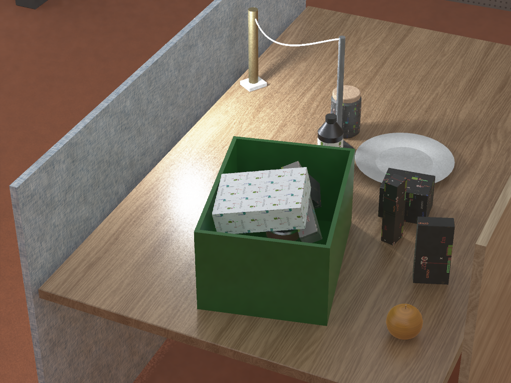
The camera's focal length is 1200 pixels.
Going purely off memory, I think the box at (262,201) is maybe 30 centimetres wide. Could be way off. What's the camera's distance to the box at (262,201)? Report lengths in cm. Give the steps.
Actual size: about 21.6 cm
Opposite edges: (214, 204), (309, 197)
Apparent size = sqrt((309 - 214)^2 + (204 - 197)^2) = 95 px
Depth = focal length * actual size / apparent size = 1200 * 21.6 / 95 = 272.8 cm
